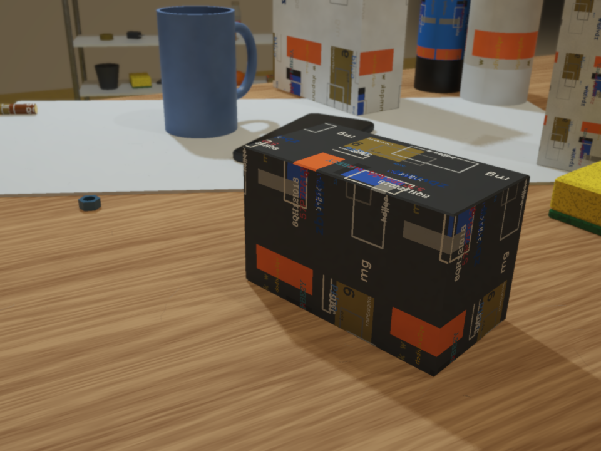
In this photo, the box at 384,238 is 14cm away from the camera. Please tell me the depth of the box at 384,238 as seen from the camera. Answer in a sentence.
The box at 384,238 has a depth from the camera of 14cm.

